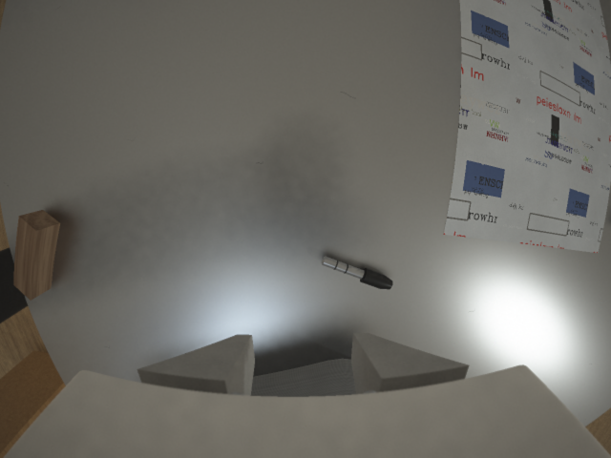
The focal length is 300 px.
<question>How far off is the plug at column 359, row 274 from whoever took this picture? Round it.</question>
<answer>19 cm</answer>
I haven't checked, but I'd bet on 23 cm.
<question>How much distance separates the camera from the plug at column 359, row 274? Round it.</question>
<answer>19 cm</answer>
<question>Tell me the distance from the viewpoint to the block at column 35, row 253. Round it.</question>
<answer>17 cm</answer>
